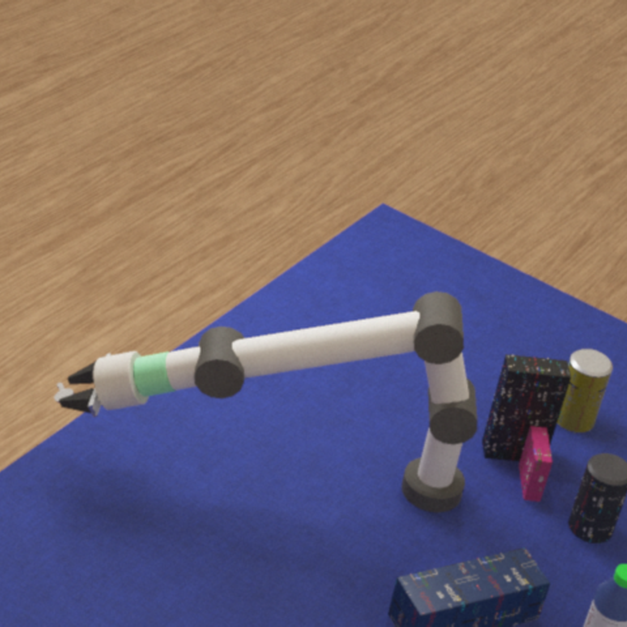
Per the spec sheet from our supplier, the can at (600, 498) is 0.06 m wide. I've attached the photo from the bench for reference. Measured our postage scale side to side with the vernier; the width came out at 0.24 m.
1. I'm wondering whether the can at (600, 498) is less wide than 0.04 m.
nope
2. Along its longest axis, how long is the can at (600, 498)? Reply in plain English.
0.12 m end to end.
